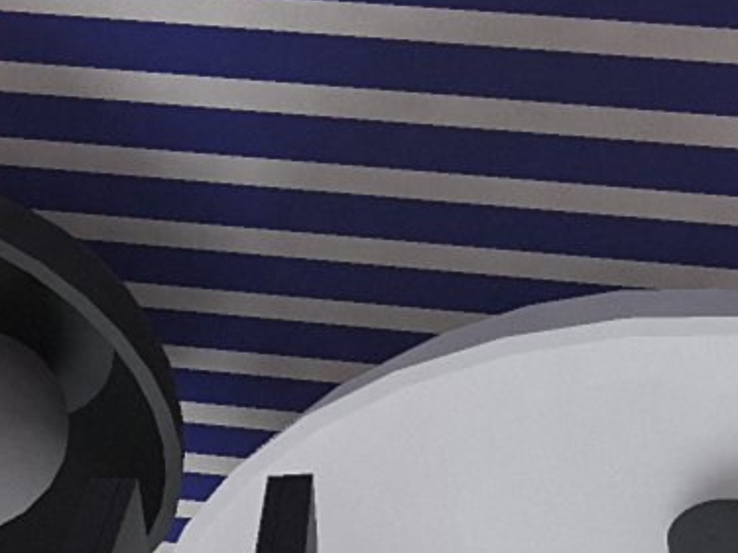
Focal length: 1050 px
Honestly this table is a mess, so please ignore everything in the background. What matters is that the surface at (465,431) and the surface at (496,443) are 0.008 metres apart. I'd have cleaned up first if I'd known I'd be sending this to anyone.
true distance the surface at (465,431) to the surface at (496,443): 0.008 metres.
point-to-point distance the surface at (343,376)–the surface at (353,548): 0.04 metres.
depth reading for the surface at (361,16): 0.183 metres.
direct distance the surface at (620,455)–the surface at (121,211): 0.117 metres.
